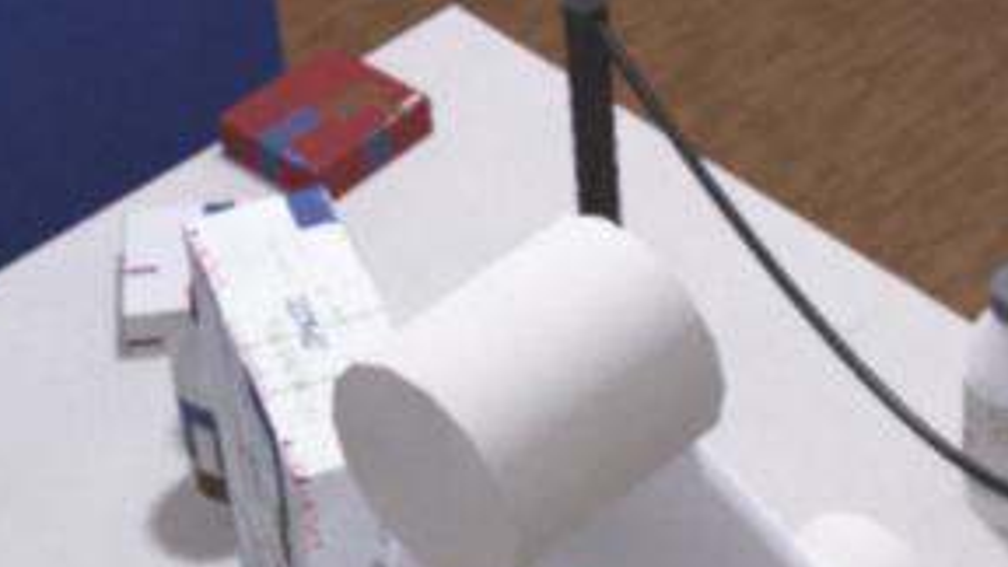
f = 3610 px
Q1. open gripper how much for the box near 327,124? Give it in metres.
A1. 0.09 meters

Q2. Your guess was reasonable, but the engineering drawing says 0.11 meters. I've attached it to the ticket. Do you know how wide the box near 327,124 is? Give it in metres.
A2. 0.11 meters

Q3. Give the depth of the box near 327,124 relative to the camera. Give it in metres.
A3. 2.3 meters

